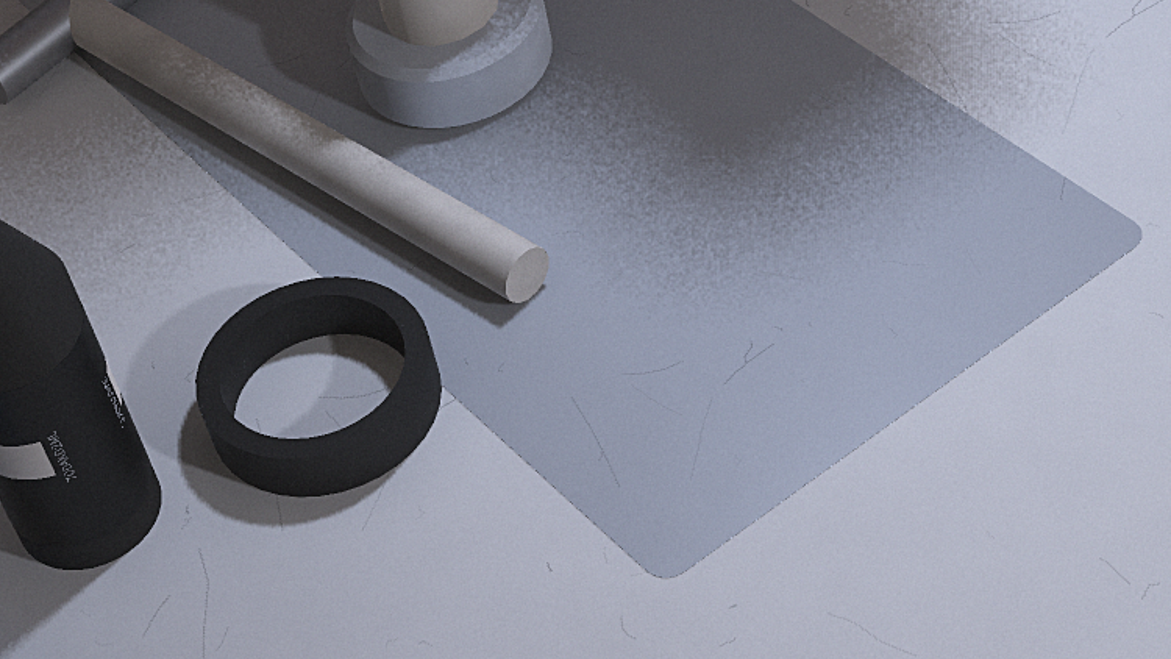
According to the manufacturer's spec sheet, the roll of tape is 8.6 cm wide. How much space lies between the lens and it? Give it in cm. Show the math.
Actual size = 8.6 cm (given)
Endpoints: (206, 424), (431, 349)
Size in the image = √((431 - 206)² + (424 - 349)²) = 237 px
Focal length ≈ 2570 px
Depth = focal length · actual size / size in the image = 2570 · 8.6 / 237 = 93.3 cm
